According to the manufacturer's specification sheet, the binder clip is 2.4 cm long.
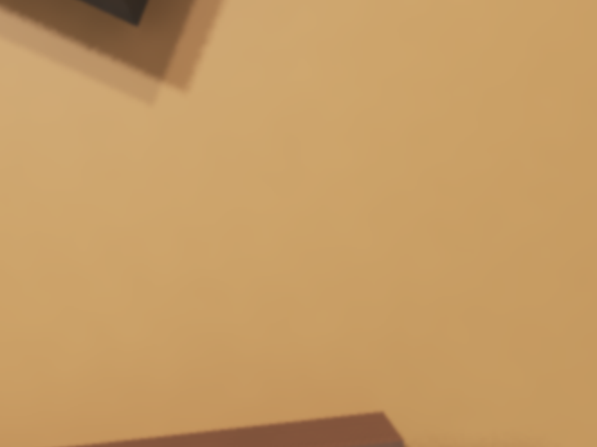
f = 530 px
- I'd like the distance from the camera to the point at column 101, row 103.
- 13.8 cm.
